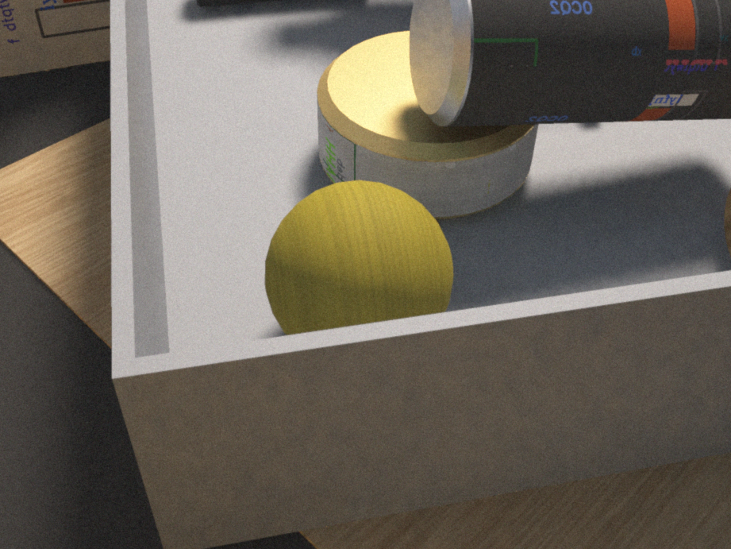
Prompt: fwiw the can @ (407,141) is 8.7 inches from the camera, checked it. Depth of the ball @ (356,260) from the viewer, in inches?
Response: 6.8

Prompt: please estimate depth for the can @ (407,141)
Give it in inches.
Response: 8.7

